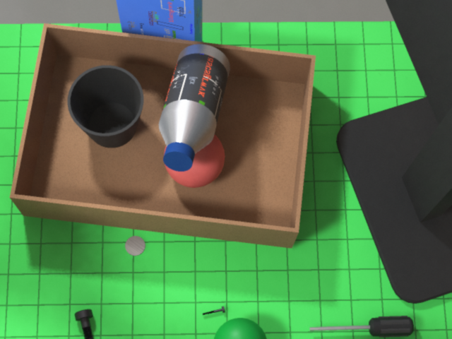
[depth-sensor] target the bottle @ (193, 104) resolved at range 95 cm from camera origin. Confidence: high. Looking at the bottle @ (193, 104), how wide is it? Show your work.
Depth ≈ 95.0 cm, as given
Opposite edges: (165, 101), (218, 114)
Size in the image = sqrt((218 - 165)^2 + (114 - 101)^2) = 55 px
Focal length ≈ 920 px
True size = depth * size in the image / focal length = 95.0 * 55 / 920 = 5.7 cm
